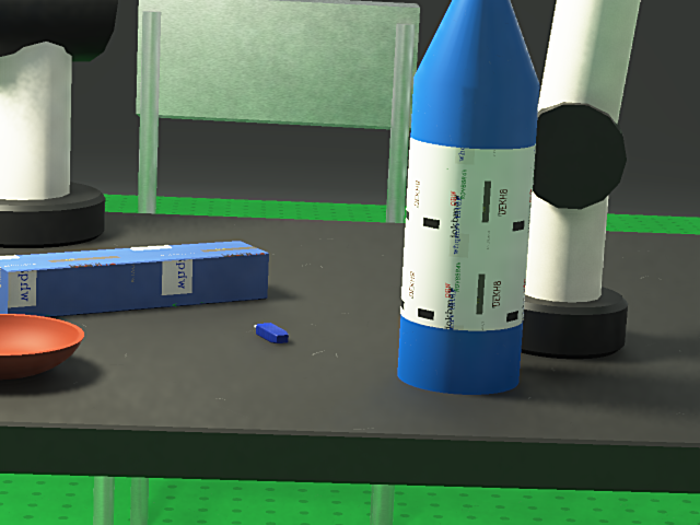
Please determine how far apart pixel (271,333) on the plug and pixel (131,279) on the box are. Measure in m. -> Estimated: 0.125m.
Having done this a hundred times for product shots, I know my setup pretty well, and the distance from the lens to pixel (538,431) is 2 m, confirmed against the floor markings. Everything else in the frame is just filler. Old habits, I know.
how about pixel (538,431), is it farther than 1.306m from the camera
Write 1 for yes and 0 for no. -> 1
